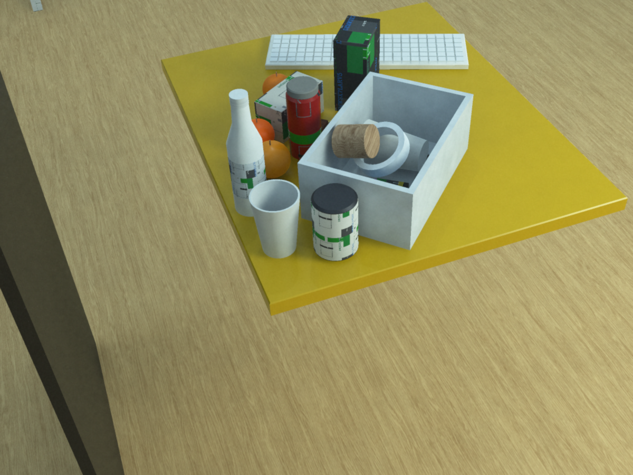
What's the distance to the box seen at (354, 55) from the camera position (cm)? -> 154
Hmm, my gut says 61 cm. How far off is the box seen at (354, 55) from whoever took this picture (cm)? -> 154
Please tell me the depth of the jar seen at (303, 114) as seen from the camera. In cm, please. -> 145
